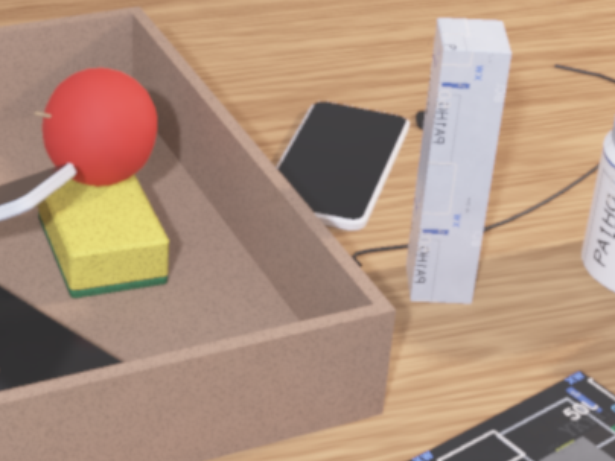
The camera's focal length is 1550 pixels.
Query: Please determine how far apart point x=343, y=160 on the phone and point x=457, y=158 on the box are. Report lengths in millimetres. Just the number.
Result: 193
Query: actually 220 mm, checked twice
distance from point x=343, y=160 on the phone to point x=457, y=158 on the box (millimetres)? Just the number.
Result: 220
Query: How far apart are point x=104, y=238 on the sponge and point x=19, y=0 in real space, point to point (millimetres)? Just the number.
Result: 481
